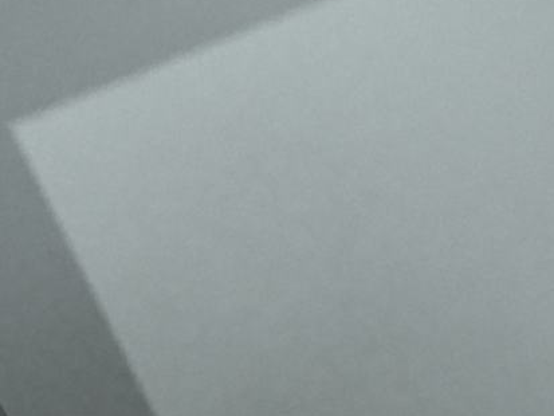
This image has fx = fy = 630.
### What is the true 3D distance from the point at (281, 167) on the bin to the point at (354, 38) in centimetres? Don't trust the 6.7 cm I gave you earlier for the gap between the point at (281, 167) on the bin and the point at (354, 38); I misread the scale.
I'd say 5.3 cm.

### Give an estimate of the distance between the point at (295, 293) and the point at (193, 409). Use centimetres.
About 6.7 cm, straight-line.

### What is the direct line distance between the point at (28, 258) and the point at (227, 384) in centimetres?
Looks like 9.3 cm.

